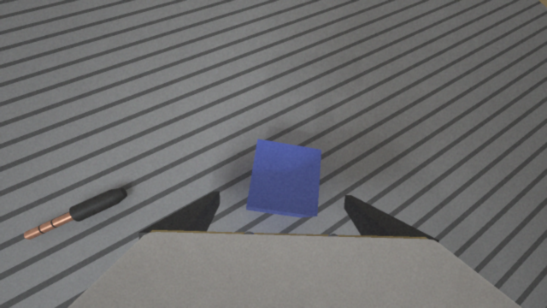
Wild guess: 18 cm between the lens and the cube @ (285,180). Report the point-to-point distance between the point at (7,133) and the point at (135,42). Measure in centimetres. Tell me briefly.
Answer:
It comes to 12.6 cm.
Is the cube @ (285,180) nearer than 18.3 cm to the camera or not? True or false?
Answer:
true
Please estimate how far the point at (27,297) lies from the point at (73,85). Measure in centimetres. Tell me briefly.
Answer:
16.2 cm or so.
